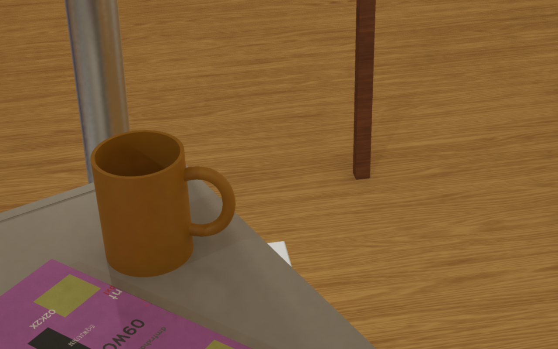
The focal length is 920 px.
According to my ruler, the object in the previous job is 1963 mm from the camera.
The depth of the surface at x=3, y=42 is 4432 mm.
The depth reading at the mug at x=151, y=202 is 668 mm.
